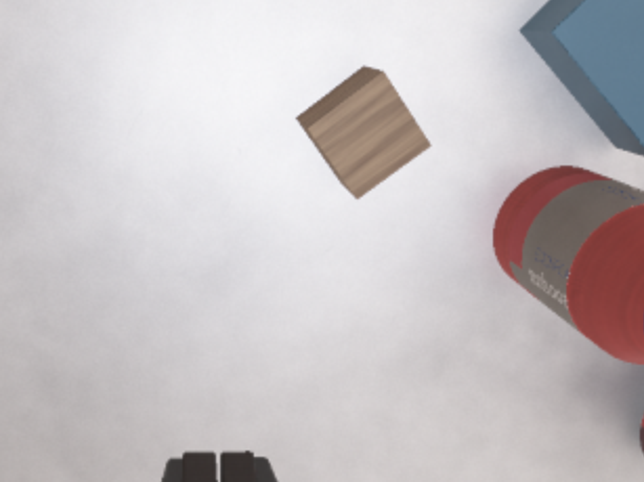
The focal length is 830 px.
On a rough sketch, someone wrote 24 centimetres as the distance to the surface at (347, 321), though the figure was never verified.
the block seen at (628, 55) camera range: 28 centimetres
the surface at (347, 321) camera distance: 31 centimetres
